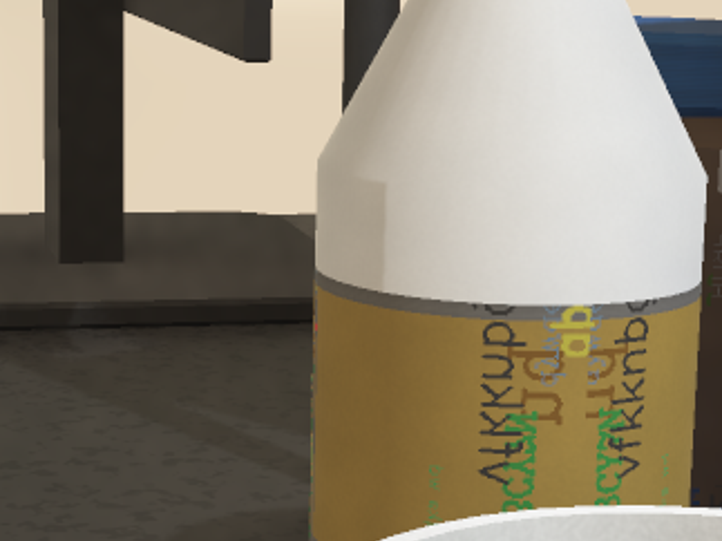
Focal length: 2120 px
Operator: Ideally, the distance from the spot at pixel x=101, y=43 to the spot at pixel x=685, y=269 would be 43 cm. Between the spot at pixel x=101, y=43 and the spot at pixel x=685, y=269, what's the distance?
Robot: 54.7 cm
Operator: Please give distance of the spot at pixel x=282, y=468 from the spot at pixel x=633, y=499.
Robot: 28.2 cm
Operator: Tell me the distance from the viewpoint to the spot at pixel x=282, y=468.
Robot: 58.8 cm
